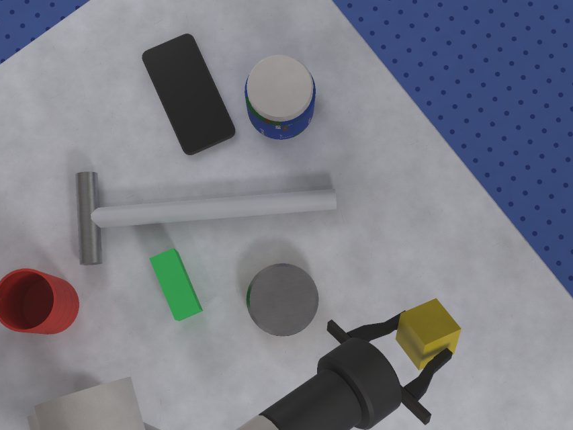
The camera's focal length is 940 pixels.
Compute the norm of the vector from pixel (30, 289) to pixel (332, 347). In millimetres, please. Around 369 millimeters
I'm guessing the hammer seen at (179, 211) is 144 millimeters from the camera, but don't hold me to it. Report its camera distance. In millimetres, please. Around 1120 millimeters
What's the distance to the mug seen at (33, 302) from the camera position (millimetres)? Around 1126 millimeters
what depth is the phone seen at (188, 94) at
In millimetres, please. Around 1159 millimeters
